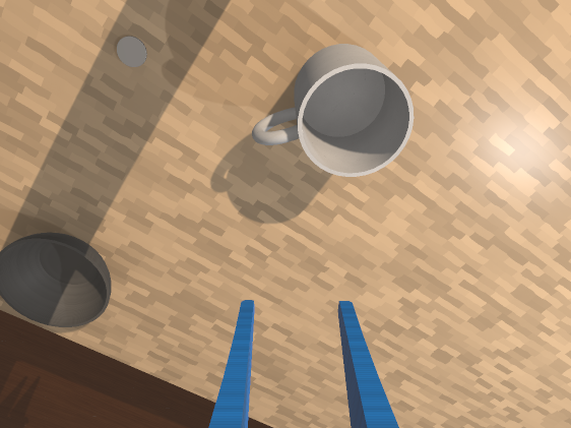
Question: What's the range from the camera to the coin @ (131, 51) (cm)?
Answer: 35.1

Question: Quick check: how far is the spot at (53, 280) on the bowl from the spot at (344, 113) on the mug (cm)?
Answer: 34.7

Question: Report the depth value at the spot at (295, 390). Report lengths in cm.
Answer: 56

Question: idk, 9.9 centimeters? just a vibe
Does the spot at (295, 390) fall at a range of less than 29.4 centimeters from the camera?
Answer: no

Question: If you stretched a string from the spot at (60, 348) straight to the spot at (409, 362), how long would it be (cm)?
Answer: 138.2

